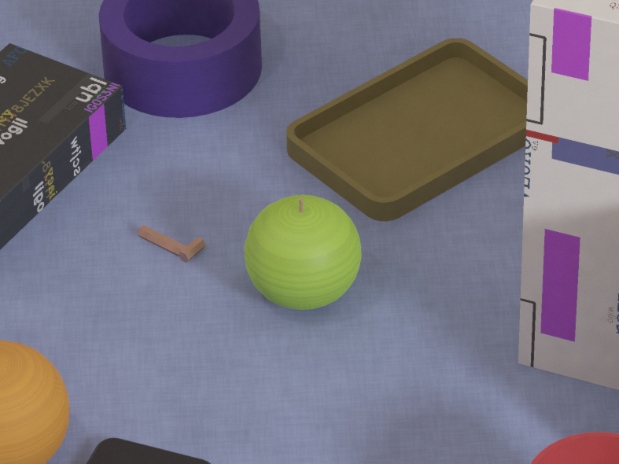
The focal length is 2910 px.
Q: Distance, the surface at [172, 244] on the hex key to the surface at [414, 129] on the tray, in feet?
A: 0.6 feet
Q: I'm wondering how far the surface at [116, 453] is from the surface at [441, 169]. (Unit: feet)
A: 1 foot
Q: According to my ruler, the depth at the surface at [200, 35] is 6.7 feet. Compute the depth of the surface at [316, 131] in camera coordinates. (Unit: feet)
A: 6.4 feet
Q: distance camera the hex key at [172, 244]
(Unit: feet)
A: 6.1 feet
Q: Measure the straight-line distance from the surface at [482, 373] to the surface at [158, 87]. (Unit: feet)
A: 1.1 feet
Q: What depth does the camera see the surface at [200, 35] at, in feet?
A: 6.7 feet
